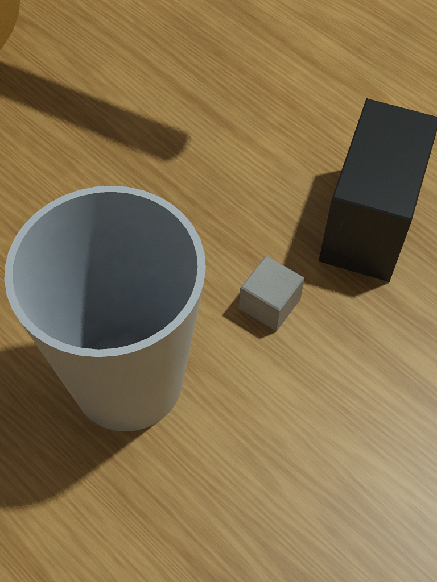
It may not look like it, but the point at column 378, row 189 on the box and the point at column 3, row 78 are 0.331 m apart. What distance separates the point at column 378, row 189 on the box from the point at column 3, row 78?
0.331 m
